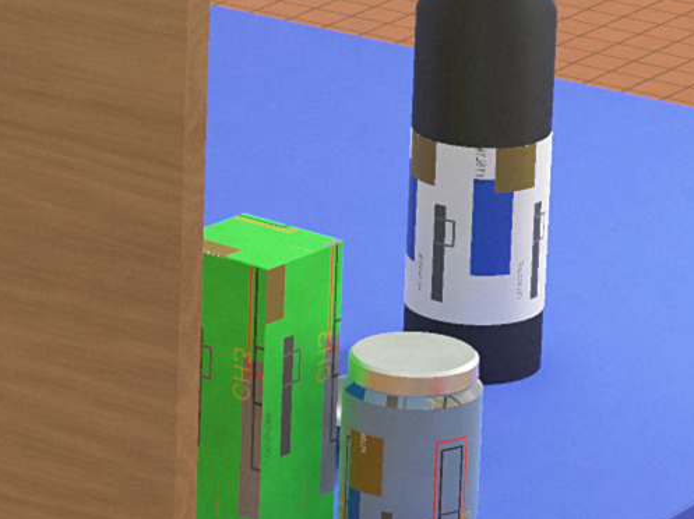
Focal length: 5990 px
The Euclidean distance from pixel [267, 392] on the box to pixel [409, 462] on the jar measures 0.1 m.
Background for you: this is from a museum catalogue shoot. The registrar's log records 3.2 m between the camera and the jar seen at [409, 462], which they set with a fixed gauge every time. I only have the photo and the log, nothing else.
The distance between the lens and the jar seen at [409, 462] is 3.2 m.
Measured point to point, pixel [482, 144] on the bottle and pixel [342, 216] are 0.4 m apart.
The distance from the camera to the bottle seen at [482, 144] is 3.5 m.
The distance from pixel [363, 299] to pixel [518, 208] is 0.2 m.
